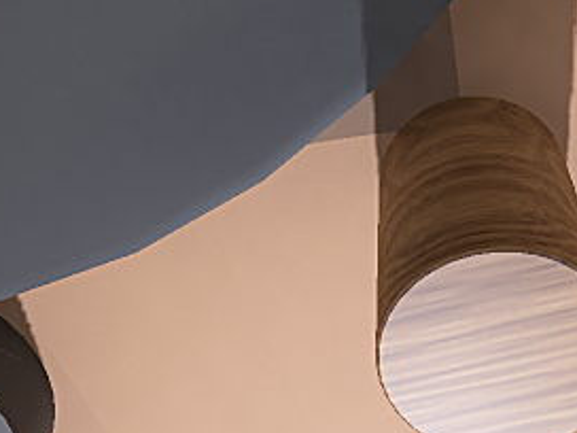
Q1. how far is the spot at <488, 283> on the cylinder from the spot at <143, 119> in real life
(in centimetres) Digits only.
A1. 6

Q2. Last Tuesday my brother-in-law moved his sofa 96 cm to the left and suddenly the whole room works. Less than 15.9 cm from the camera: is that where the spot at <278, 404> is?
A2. no

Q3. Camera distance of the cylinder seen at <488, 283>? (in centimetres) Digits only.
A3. 12.9

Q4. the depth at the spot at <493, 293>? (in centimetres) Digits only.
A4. 13

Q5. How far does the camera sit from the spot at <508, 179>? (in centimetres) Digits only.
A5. 14.5

